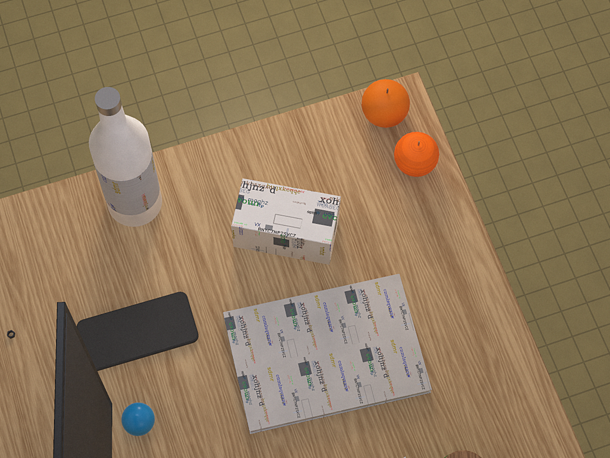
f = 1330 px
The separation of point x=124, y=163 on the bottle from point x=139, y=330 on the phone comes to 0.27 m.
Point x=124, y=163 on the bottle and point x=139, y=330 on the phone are 0.27 m apart.
